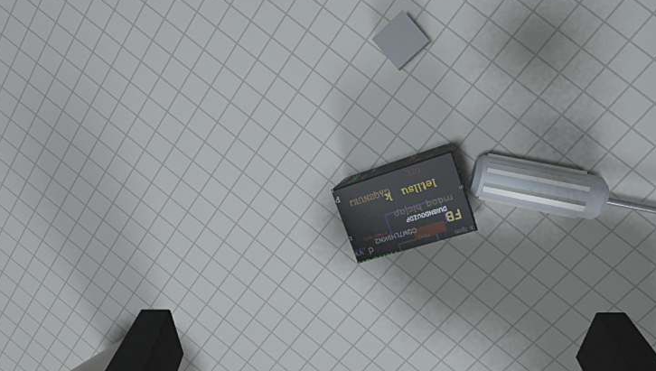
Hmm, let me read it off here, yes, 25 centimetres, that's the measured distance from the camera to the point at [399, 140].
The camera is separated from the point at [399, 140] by 25 centimetres.
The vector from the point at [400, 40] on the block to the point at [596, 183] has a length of 12 centimetres.
